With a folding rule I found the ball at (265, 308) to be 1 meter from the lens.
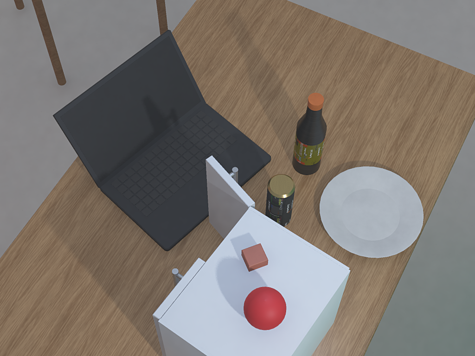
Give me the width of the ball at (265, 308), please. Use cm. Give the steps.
Depth ≈ 100.0 cm, as given
Edges: (249, 323), (280, 293)
Span in pixels = √((280 - 249)² + (323 - 293)²) = 43 px
Focal length ≈ 780 px
Actual span = depth · span in pixels / focal length = 100.0 · 43 / 780 = 5.5 cm
